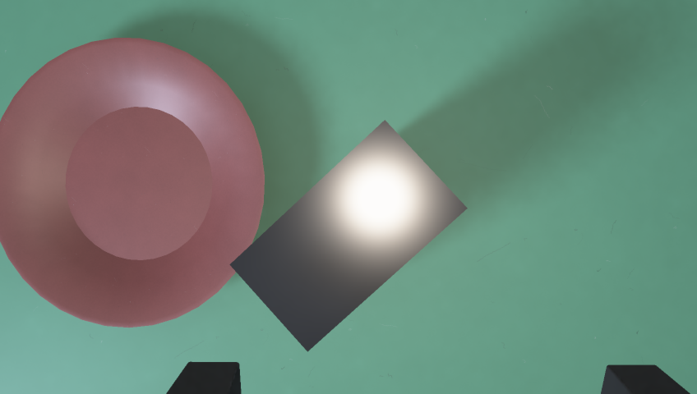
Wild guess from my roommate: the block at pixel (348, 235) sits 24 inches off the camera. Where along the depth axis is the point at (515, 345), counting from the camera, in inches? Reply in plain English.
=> The camera depth at the point at (515, 345) is 9.7 inches.
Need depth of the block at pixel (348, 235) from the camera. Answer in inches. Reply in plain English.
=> Measured from the camera, the block at pixel (348, 235) is 7 inches away.
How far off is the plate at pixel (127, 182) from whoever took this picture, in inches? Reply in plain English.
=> The depth of the plate at pixel (127, 182) is 10.3 inches.
